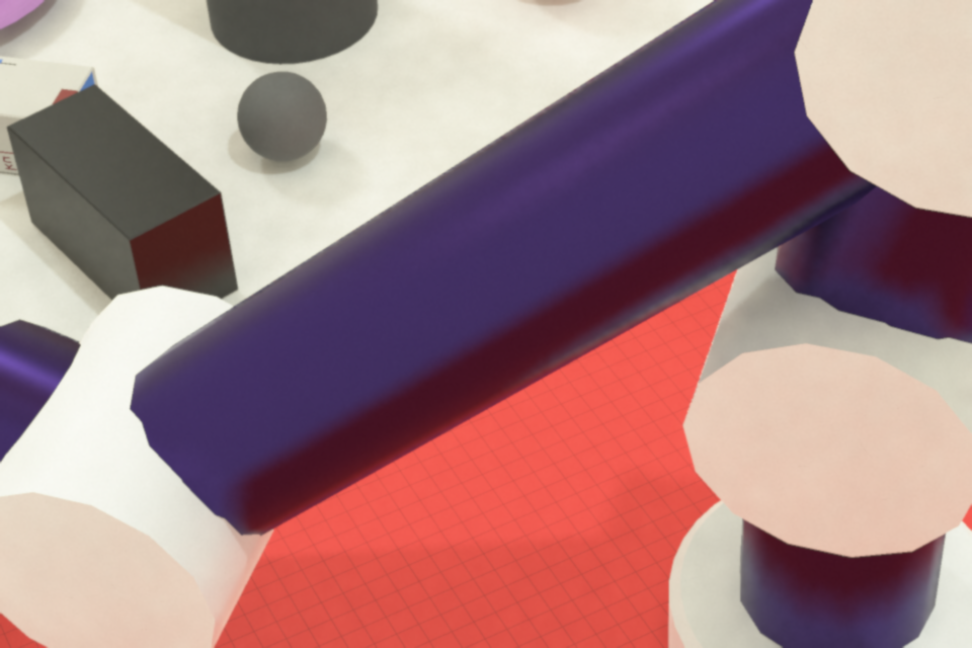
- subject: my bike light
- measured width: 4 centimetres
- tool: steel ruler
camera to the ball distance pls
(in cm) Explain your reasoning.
Physical size ≈ 4.2 cm
Endpoints: (250, 84), (313, 147)
Size in pixels = √((313 - 250)² + (147 - 84)²) = 89 px
Focal length ≈ 2120 px
Depth = focal length · physical size / size in pixels = 2120 · 4.2 / 89 = 100.0 cm
